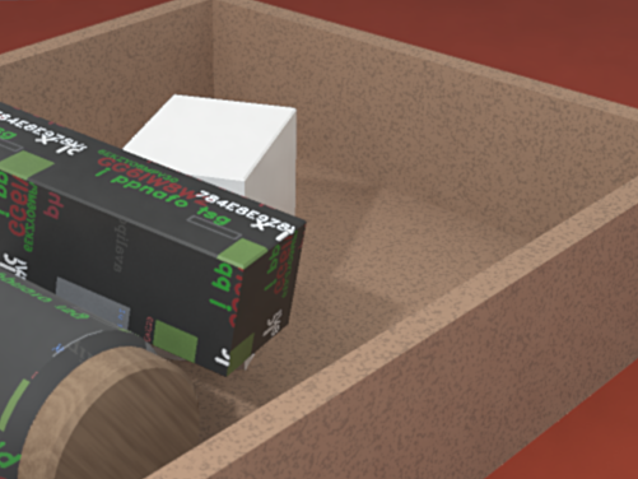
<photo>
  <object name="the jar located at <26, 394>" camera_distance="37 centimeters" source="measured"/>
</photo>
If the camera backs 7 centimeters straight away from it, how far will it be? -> 44 centimeters
